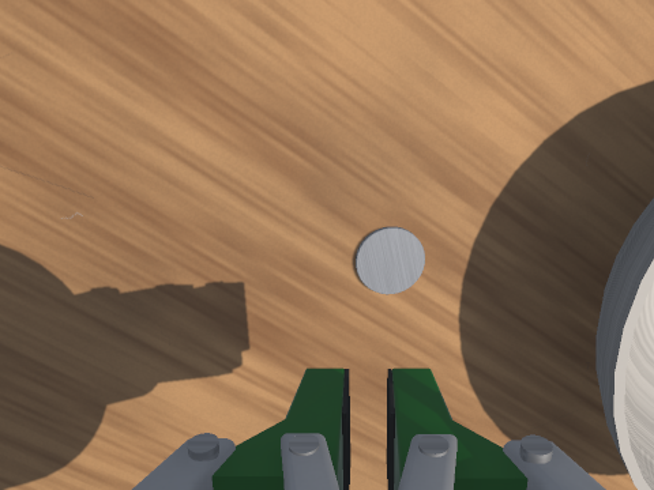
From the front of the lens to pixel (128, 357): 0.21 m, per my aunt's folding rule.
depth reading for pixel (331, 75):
0.188 m
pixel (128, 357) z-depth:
0.21 m
